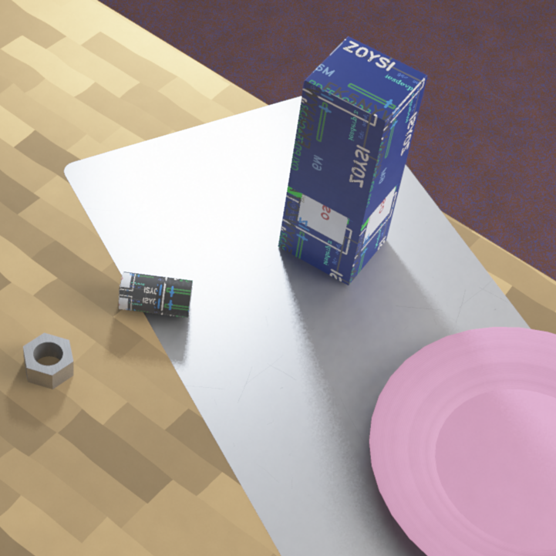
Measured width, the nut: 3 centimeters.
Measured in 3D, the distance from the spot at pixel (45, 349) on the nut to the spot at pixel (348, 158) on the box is 23 centimeters.
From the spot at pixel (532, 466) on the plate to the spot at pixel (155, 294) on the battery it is 27 centimeters.
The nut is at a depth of 90 centimeters.
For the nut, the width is 3 centimeters.
